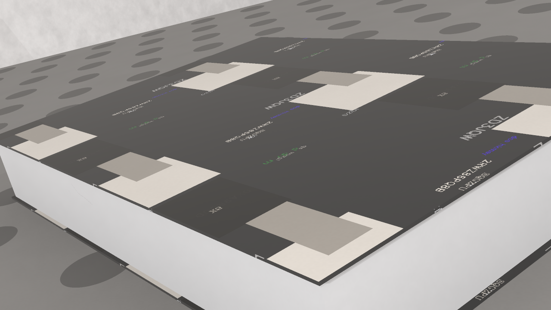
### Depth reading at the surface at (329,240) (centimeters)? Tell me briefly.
Estimated at 15.4 cm.

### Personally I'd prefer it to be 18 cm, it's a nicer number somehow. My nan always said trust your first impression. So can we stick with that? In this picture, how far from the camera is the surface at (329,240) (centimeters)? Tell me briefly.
About 15.4 cm.

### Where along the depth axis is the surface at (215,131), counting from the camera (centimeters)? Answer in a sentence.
The depth is 24.9 cm.

